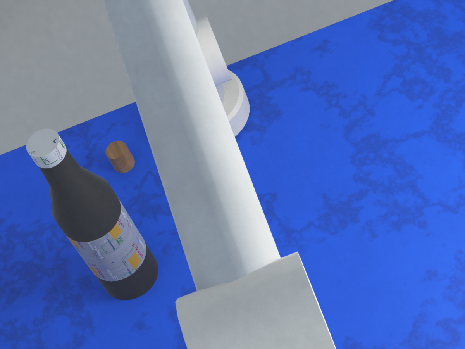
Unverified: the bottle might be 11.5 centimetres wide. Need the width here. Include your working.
Distance from the camera: about 99.7 cm
Edge pixels: (63, 231), (115, 194)
Size in pixels = sqrt((115 - 63)^2 + (231 - 194)^2) = 64 px
Focal length: about 1080 px
Actual size = distance from the camera * size in pixels / focal length = 99.7 * 64 / 1080 = 5.9 cm
